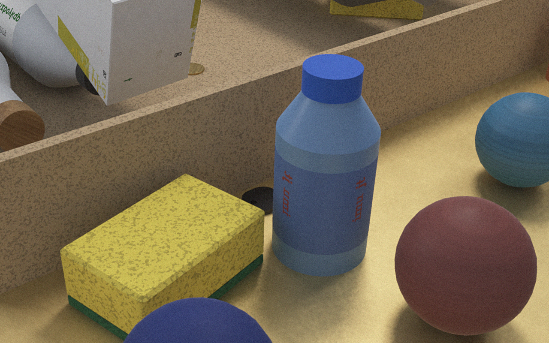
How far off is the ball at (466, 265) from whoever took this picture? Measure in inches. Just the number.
12.4
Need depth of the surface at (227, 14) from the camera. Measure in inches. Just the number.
27.9
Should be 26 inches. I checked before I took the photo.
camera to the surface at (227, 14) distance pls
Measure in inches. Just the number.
26
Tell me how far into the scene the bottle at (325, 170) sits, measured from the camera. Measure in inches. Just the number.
12.9
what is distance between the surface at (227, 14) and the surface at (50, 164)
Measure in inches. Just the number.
14.4
